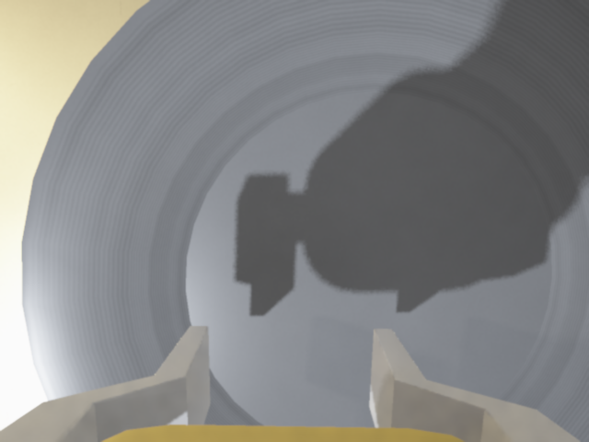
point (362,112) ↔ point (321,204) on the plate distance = 33 millimeters
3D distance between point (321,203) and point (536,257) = 79 millimeters
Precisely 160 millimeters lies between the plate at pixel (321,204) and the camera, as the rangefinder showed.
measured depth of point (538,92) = 153 millimeters
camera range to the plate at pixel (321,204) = 160 millimeters
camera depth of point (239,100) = 150 millimeters
